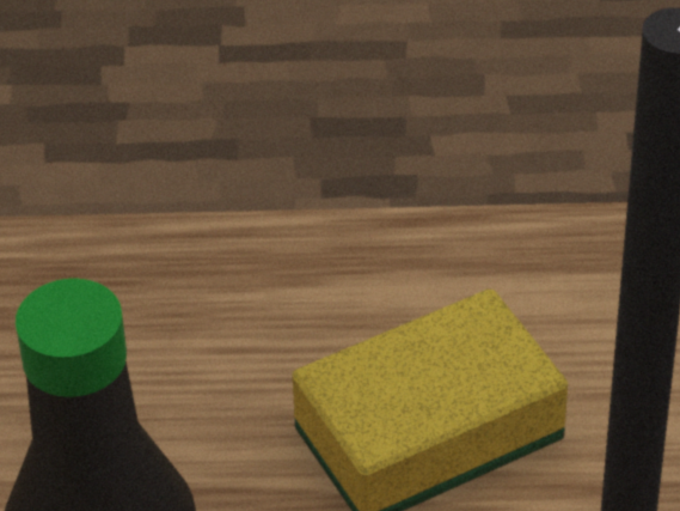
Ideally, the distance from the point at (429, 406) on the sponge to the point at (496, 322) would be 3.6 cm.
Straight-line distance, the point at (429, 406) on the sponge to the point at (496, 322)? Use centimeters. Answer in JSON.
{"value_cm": 5}

